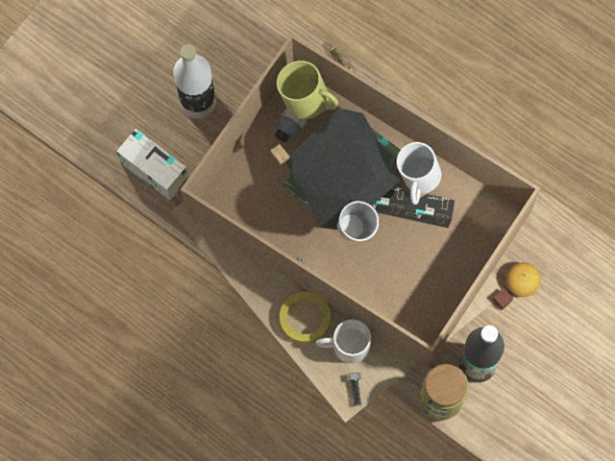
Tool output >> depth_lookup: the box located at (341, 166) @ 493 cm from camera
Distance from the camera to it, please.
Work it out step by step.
Distance from the camera ≈ 493.0 cm, as given
So the depth is 493.0 cm.
